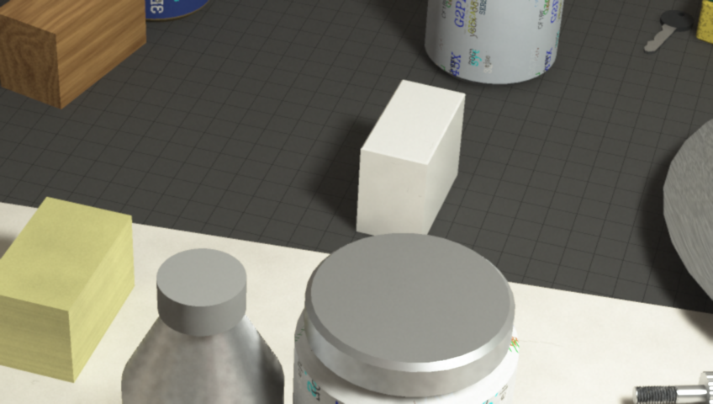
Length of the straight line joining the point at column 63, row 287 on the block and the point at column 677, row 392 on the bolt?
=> About 11in.
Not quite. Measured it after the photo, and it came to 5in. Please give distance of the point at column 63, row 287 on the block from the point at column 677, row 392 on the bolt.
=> 5in.
